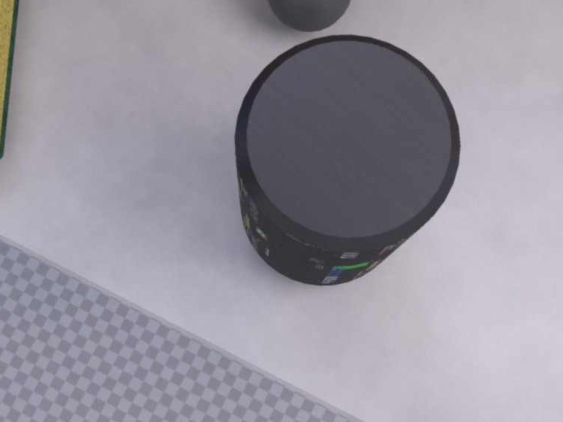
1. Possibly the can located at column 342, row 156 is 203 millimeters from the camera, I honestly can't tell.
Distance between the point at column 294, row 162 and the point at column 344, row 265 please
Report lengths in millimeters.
I get 51 millimeters.
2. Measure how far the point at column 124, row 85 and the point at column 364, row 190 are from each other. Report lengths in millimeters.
About 165 millimeters.
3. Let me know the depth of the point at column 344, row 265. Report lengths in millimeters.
The camera is 286 millimeters from the point at column 344, row 265.
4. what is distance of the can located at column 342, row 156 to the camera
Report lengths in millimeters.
The depth is 255 millimeters.
